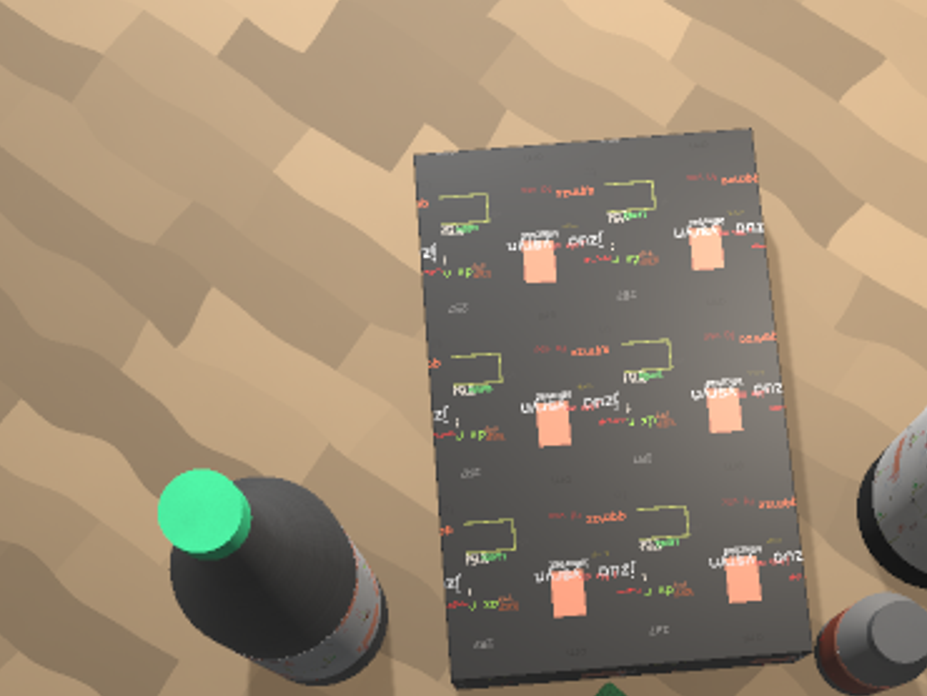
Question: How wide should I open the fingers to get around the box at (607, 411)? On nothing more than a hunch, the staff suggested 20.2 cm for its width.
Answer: approx. 18.3 cm

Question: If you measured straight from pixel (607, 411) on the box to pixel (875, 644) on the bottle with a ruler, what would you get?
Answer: approx. 18.4 cm

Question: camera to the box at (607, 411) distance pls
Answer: approx. 78.9 cm

